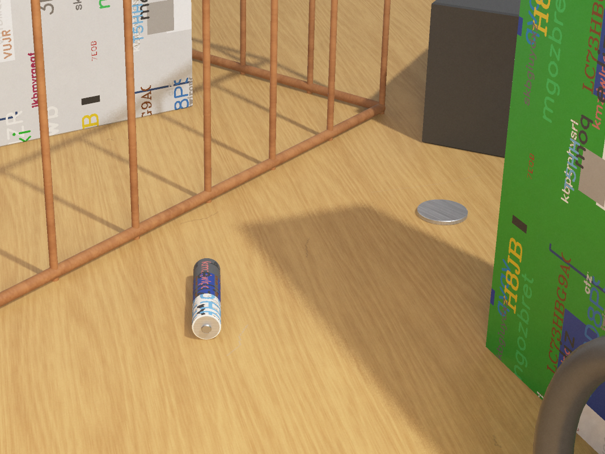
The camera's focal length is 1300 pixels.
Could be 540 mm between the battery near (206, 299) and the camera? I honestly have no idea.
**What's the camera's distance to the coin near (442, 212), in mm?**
567

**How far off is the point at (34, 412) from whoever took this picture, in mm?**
429

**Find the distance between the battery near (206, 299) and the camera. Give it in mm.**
477

